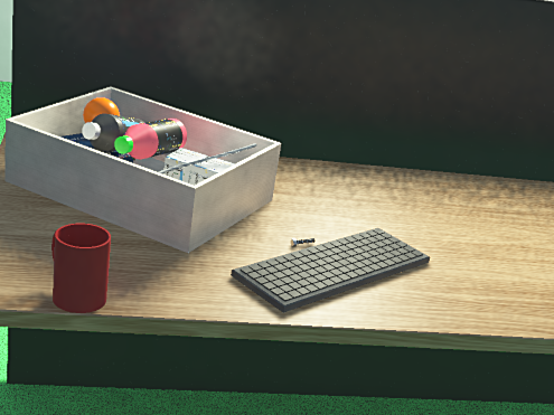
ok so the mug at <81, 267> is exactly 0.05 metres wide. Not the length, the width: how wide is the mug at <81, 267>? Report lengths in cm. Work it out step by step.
Physical size ~ 5.0 cm (your figure)
Answer: 5.0 cm
